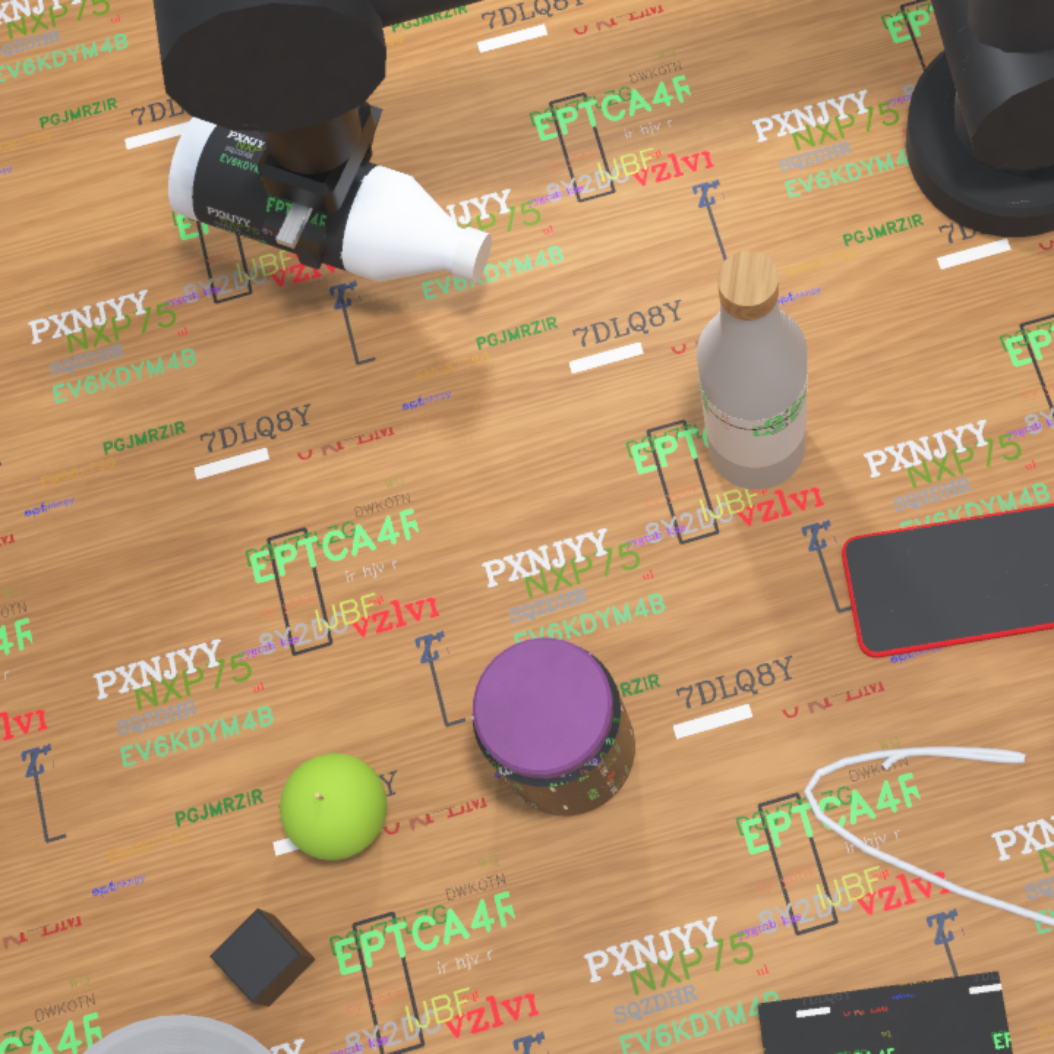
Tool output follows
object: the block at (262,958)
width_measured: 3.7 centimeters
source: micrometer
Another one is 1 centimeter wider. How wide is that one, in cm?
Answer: 4.7 centimeters
